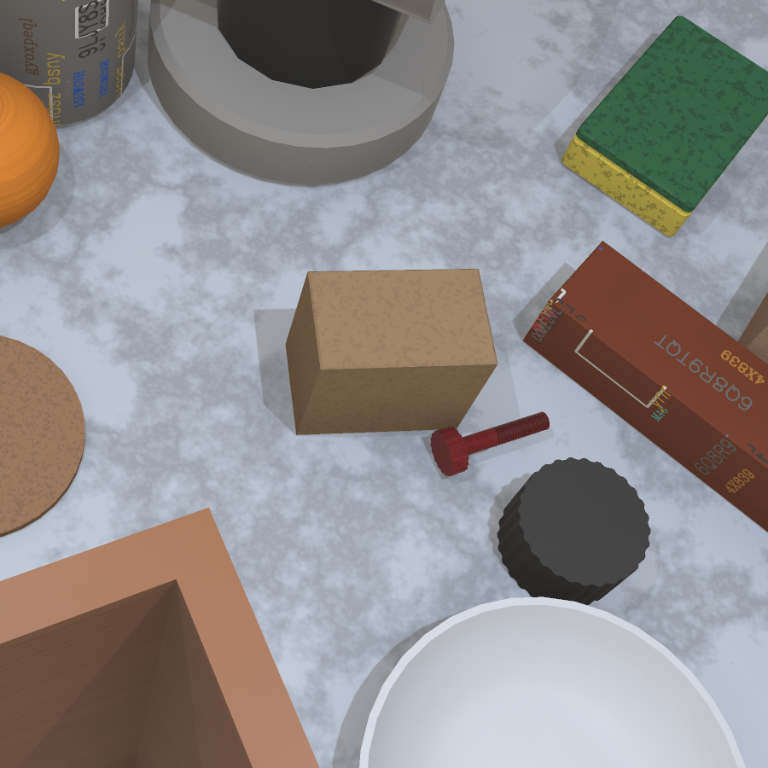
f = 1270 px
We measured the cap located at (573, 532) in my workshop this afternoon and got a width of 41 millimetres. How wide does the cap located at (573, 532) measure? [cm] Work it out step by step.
True span ≈ 4.1 cm, as given
There's nothing to calculate: the width is 4.1 cm.
